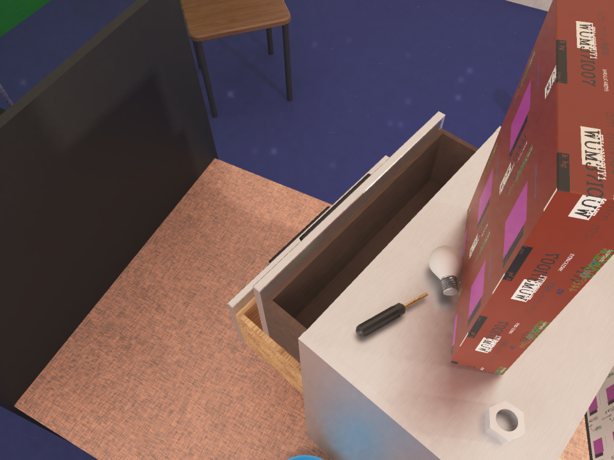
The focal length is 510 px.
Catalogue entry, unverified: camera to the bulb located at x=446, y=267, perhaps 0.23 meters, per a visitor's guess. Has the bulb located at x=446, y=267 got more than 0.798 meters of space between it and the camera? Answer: No.
